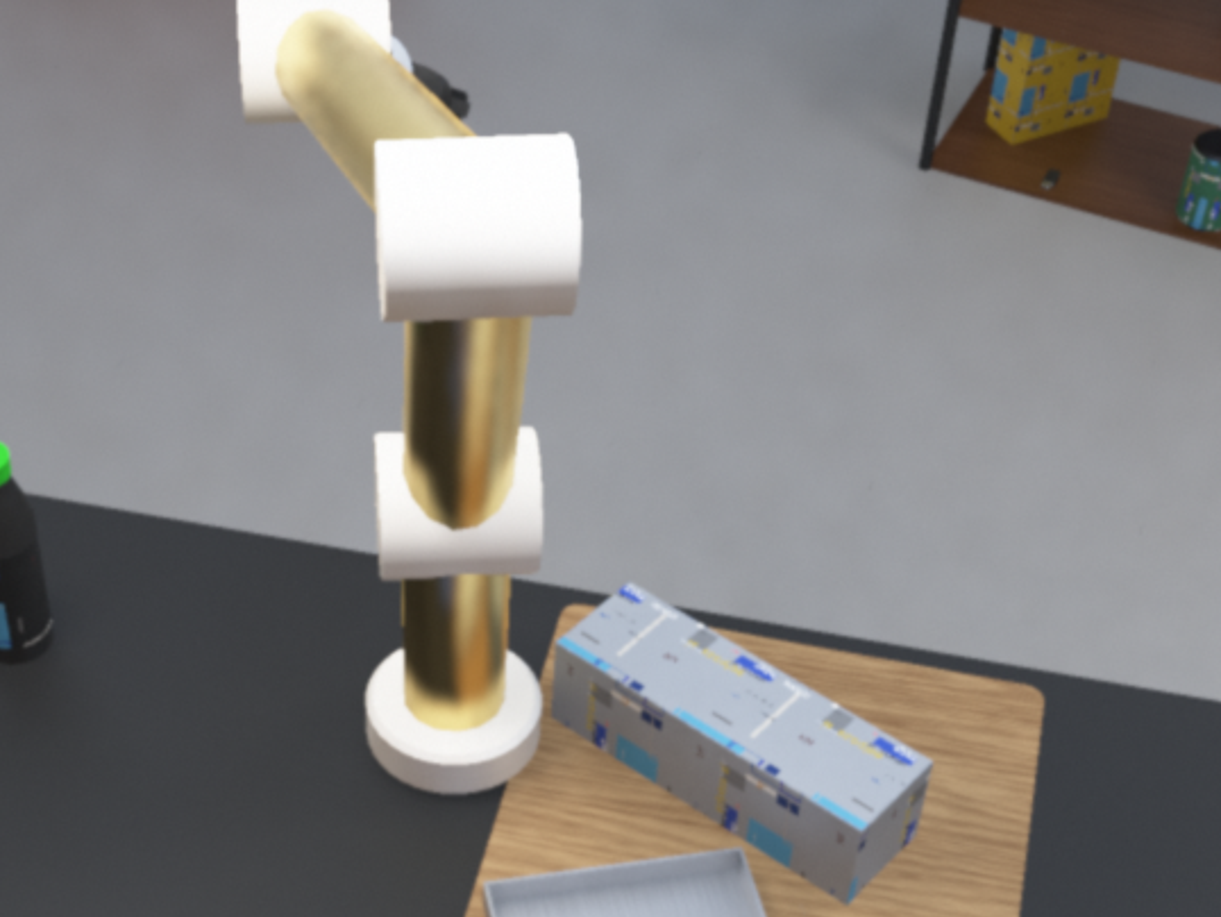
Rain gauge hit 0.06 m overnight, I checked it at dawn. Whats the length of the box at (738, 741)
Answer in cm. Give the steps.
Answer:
Depth ≈ 143.5 cm
Edges: (571, 631), (904, 843)
Apparent span = √((904 - 571)² + (843 - 631)²) = 395 px
Focal length ≈ 2390 px
Physical span = depth × apparent span / focal length = 143.5 × 395 / 2390 = 23.7 cm
